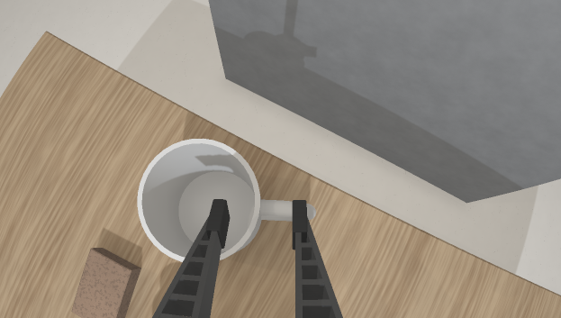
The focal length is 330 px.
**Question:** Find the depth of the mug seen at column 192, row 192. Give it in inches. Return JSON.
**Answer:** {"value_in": 10.4}

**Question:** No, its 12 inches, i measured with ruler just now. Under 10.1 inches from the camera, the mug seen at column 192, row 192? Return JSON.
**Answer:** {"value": false}

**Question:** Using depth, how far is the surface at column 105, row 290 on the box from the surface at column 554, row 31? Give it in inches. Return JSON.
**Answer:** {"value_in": 25.8}

